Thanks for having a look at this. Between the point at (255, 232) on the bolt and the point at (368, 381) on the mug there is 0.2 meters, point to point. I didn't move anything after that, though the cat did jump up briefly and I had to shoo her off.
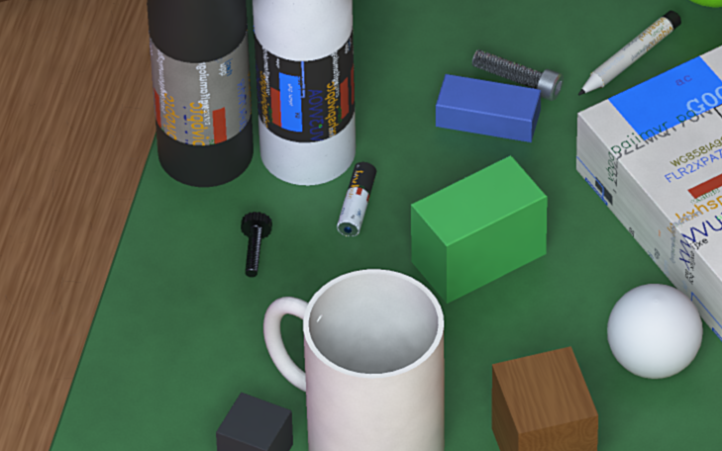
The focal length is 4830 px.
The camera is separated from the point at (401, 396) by 2.4 meters.
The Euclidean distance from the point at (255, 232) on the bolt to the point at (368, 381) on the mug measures 0.2 meters.
